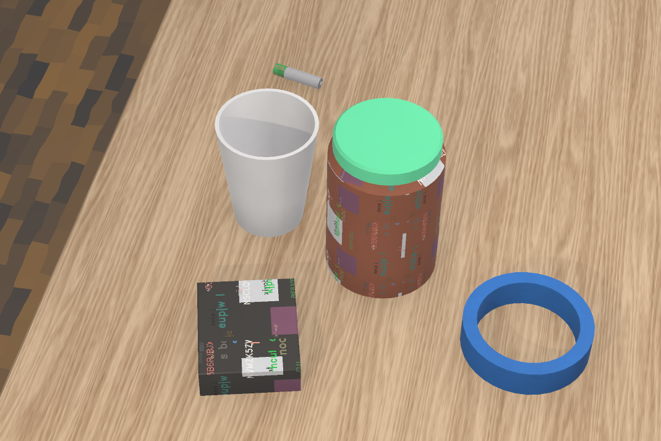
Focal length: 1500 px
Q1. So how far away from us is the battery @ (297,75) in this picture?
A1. 130.4 centimetres

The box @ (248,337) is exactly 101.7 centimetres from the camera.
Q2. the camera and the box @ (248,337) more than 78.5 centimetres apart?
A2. Yes

